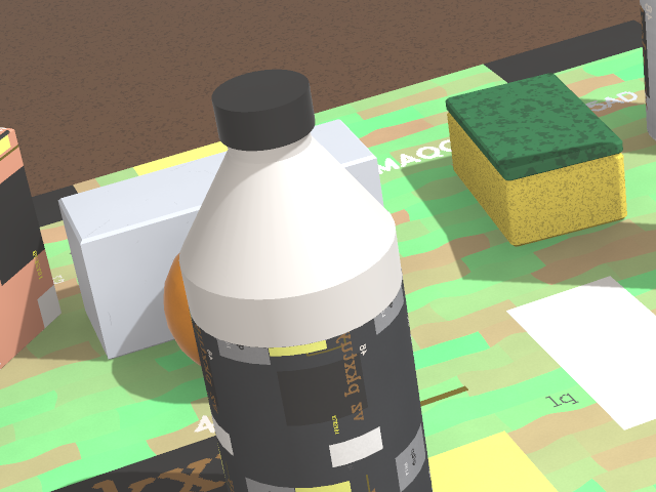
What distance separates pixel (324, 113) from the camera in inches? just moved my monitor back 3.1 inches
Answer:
About 36 inches from the camera.
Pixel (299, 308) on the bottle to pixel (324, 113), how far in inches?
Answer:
approx 16.1 inches
